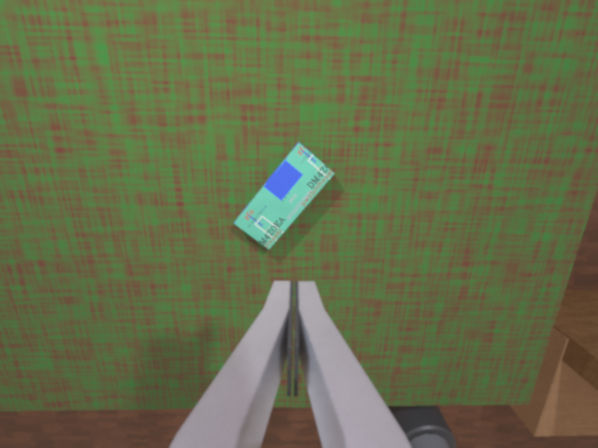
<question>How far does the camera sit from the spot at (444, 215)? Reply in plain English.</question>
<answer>Around 13.9 in.</answer>
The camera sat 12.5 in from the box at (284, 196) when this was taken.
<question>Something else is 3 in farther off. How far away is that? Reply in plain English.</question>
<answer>It works out to 15.5 in.</answer>
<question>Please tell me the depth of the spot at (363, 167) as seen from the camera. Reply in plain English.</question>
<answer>13.1 in from the camera.</answer>
